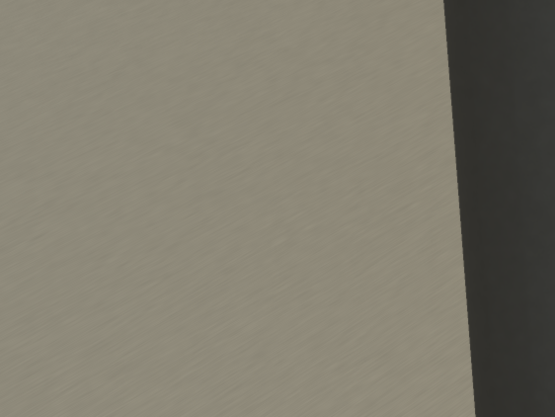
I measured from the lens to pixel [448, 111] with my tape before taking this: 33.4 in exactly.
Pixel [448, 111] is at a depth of 33.4 in.
